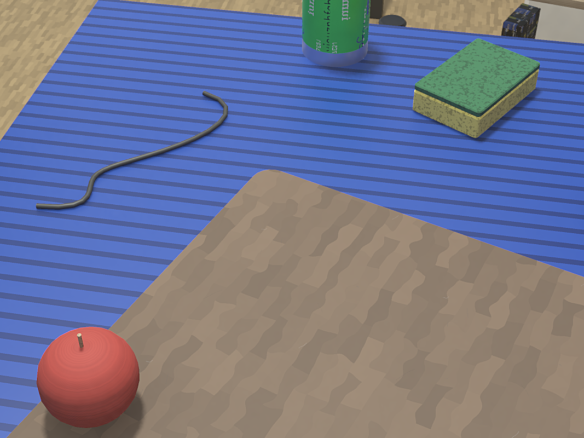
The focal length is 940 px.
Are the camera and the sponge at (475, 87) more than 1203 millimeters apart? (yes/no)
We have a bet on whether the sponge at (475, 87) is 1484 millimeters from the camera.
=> No.
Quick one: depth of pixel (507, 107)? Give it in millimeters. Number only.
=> 850
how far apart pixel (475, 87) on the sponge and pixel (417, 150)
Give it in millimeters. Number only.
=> 83
